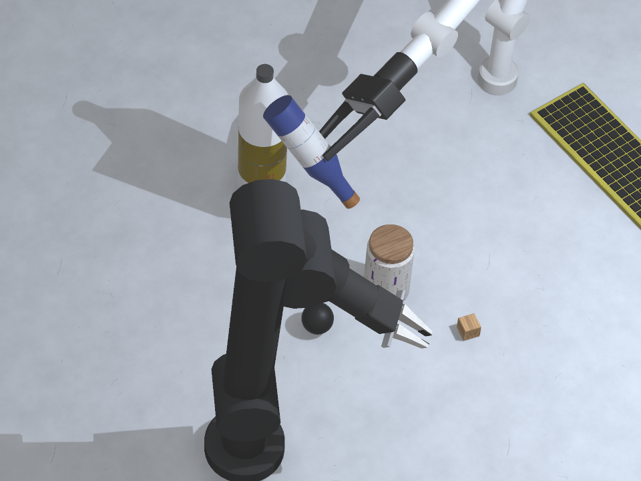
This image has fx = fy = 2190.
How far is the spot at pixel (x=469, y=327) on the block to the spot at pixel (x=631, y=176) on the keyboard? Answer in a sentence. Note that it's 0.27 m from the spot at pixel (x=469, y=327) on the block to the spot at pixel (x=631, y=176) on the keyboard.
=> I'll go with the given 0.27 m.
